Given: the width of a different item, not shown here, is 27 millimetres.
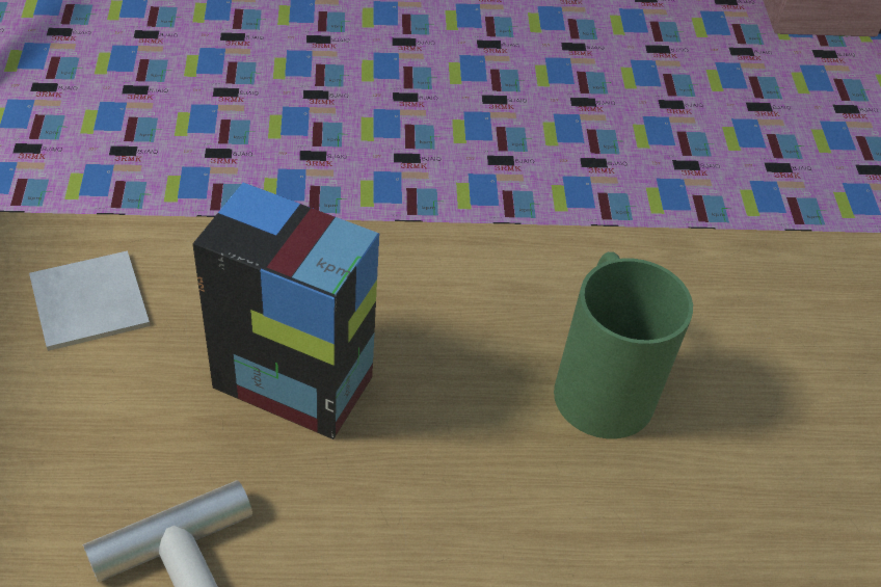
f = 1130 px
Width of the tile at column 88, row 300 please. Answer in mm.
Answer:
78 millimetres
